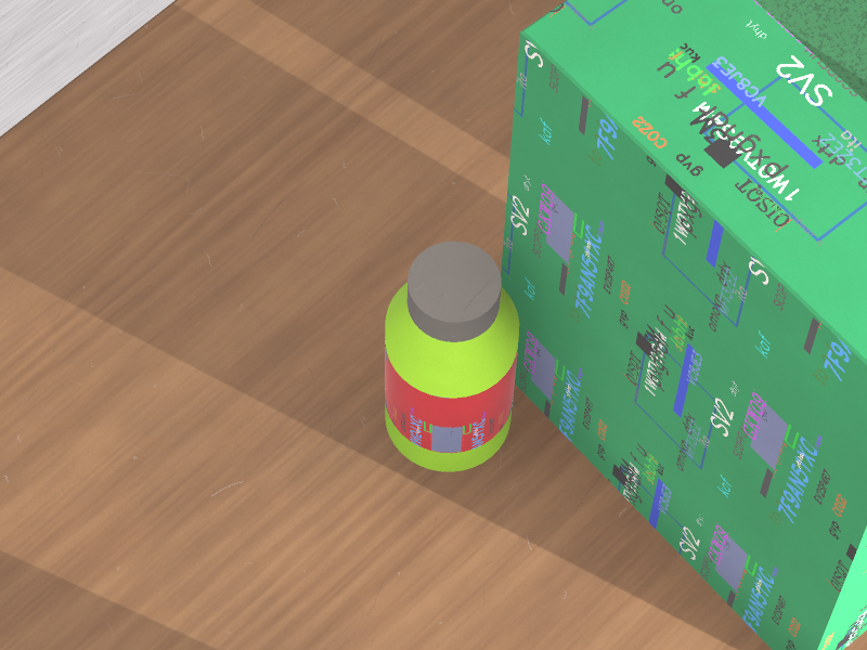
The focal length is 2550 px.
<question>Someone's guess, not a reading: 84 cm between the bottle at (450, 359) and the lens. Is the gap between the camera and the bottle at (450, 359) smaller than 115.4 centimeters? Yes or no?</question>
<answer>Yes.</answer>
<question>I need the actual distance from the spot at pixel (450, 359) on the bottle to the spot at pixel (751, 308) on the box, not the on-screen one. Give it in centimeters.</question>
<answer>13.7 centimeters.</answer>
